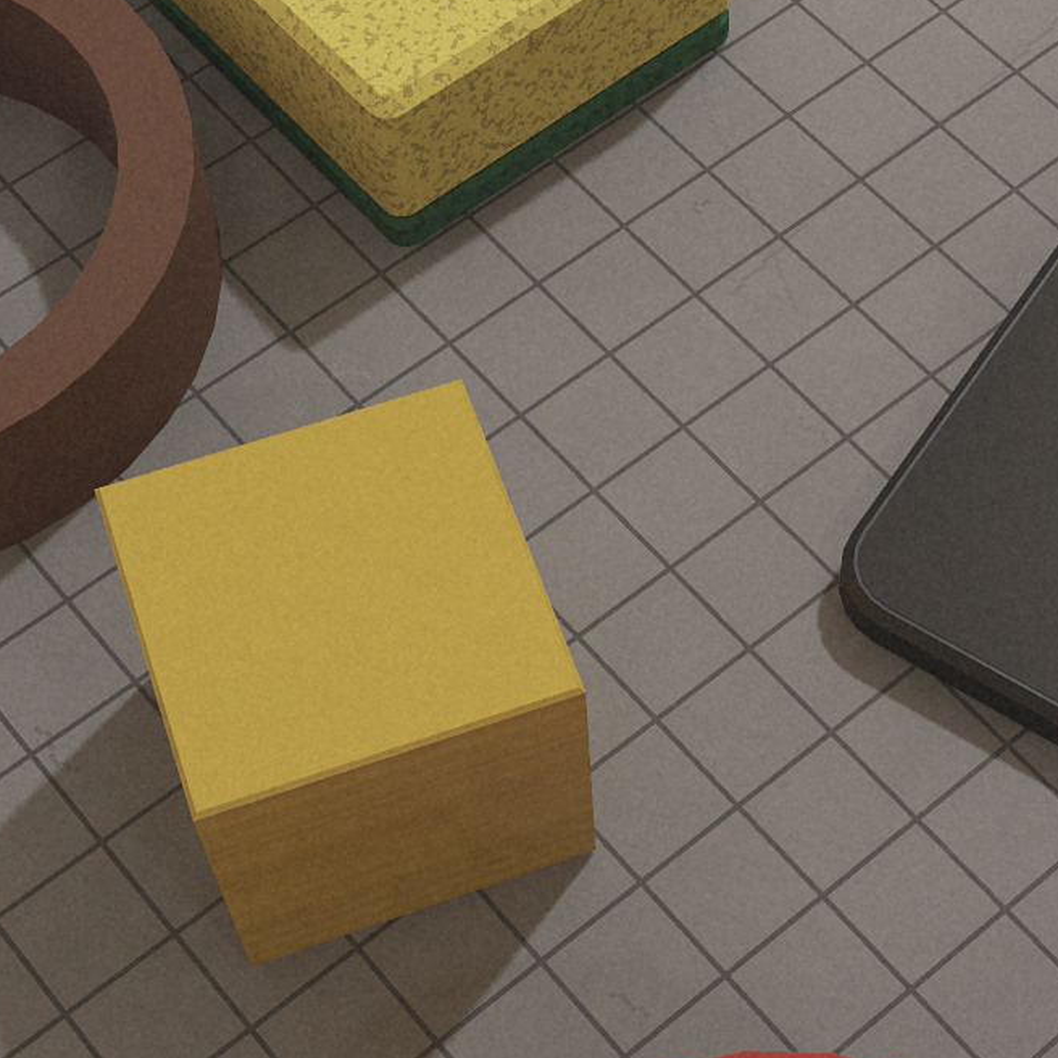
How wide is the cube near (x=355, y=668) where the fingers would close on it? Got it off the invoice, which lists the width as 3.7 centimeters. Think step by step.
Real span: about 3.7 cm, as given
There's nothing to calculate: the width is 3.7 cm.
